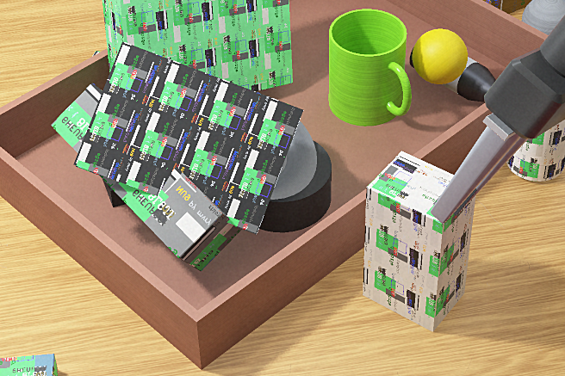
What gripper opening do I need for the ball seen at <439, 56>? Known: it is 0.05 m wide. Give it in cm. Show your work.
Actual span ~ 5.0 cm (given)
There's nothing to calculate: the width is 5.0 cm.
